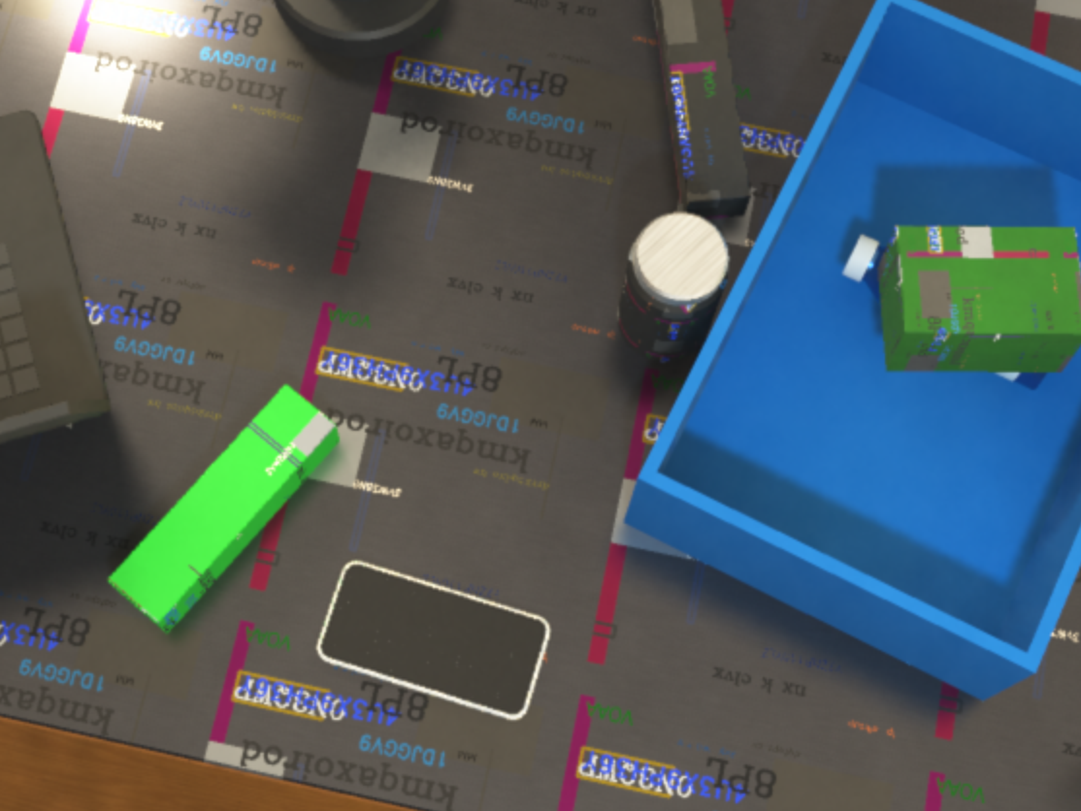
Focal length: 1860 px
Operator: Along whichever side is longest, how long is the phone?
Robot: 142 millimeters.
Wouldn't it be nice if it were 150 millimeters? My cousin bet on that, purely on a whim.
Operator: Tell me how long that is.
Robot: around 142 millimeters
